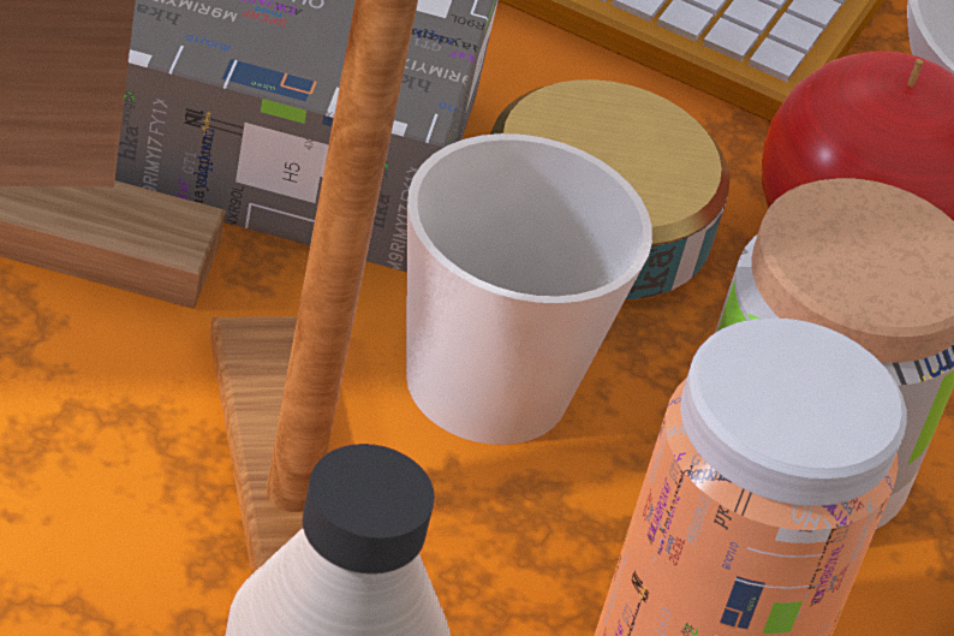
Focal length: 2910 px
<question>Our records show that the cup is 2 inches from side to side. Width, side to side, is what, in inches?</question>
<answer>Based on your figure, 2 inches.</answer>
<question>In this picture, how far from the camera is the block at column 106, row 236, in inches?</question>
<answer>That's 27.5 inches.</answer>
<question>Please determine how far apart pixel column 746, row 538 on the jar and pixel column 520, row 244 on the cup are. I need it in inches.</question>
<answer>5.6 inches</answer>
